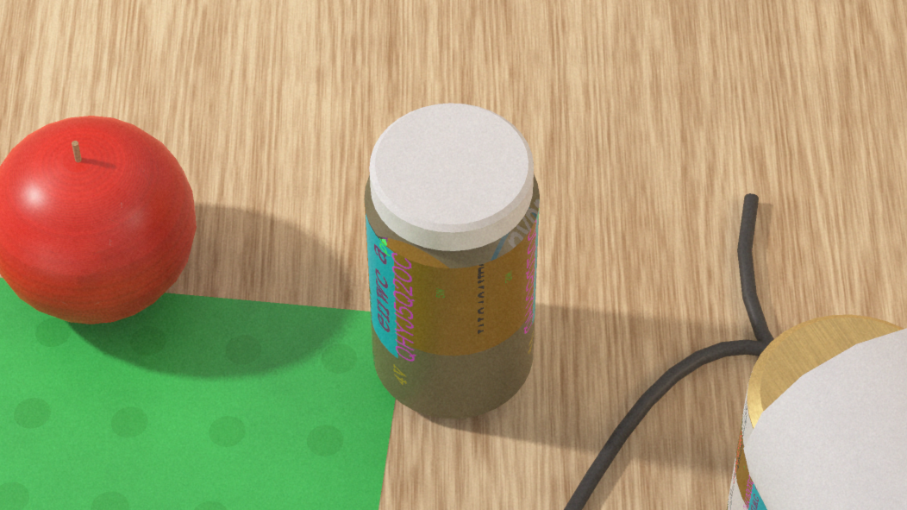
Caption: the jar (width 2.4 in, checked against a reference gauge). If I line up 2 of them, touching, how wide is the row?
4.8 in.

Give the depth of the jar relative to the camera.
33.2 in.

